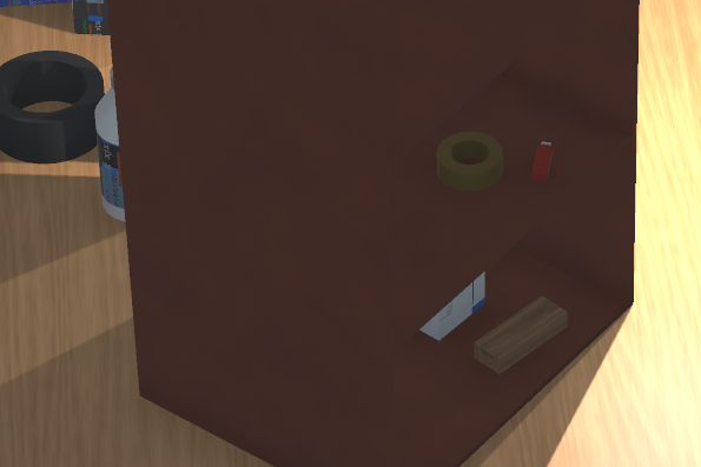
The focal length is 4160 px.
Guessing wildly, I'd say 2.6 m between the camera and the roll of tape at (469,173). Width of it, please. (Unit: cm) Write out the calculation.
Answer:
Distance from the camera ≈ 345.3 cm
Endpoints: (437, 161), (502, 161)
Size in the image = 502 − 437 = 65 px
Actual size = distance from the camera × size in the image ÷ focal length = 345.3 × 65 ÷ 4160 = 5.4 cm
